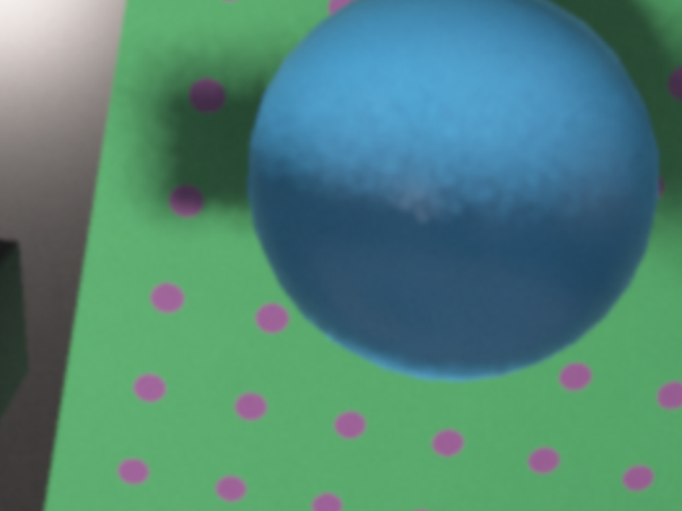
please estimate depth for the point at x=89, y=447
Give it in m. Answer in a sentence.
It's roughly 0.203 m from the lens.
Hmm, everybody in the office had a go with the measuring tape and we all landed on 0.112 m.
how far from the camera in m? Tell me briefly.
According to the information above, 0.112 m.
